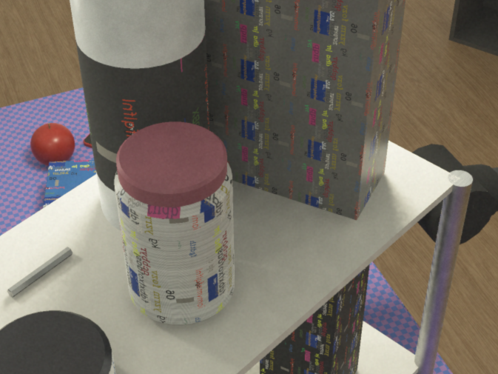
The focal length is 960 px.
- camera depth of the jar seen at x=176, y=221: 587 mm.
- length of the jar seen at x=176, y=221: 138 mm.
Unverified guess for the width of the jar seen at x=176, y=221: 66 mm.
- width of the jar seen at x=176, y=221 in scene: 73 mm.
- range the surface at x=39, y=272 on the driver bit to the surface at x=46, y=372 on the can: 119 mm.
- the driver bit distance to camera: 692 mm.
